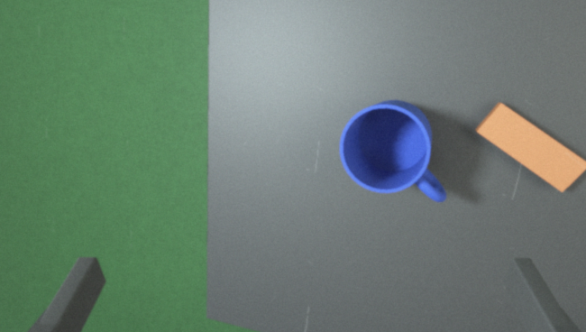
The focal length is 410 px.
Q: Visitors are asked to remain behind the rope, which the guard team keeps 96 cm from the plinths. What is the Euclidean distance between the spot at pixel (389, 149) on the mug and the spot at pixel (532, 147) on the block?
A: Just about 13.7 cm.
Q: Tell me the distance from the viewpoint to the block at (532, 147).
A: The depth is 39.2 cm.
